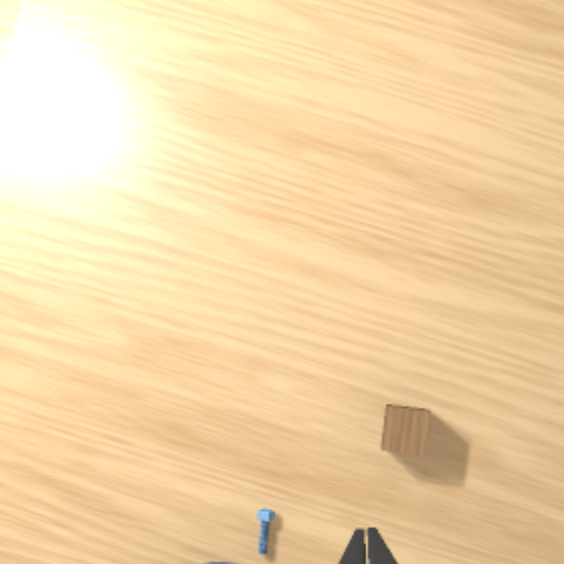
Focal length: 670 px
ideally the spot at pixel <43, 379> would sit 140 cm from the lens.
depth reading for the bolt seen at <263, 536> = 40.9 cm.
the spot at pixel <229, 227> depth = 44.6 cm.
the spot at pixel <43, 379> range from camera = 44.9 cm.
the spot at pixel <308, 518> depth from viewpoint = 41.4 cm.
